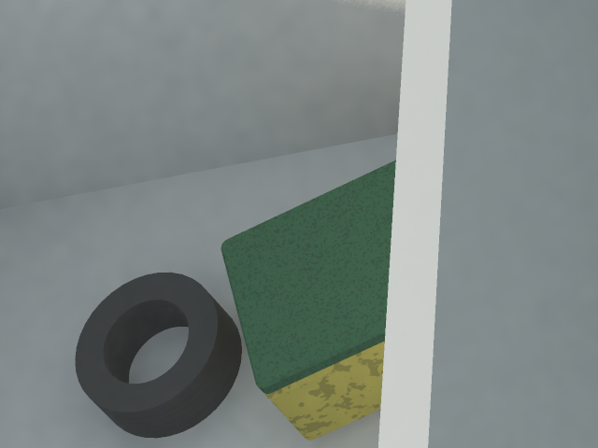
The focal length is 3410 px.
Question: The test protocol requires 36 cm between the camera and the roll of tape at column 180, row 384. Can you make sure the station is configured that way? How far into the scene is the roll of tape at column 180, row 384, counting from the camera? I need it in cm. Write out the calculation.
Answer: Actual size ~ 5.2 cm
Edge pixels: (103, 410), (214, 299)
Apparent size = sqrt((214 - 103)**2 + (410 - 299)**2) = 157 px
Distance = focal length * actual size / apparent size = 3410 * 5.2 / 157 = 112.9 cm
